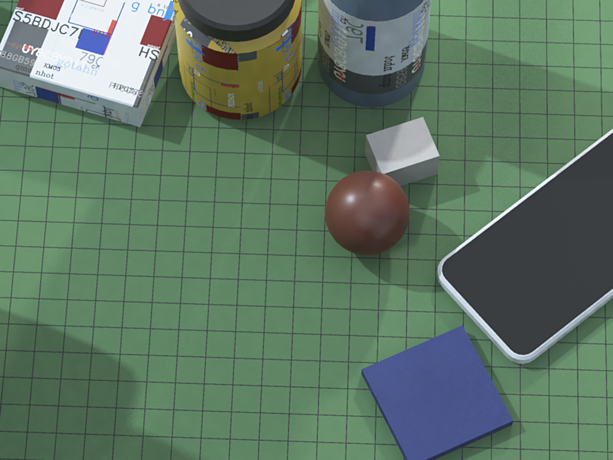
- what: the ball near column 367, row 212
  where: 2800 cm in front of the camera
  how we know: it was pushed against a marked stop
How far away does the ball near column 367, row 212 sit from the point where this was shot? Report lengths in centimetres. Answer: It looks closer to 119.2 cm, so I'd double-check that 2800 cm.
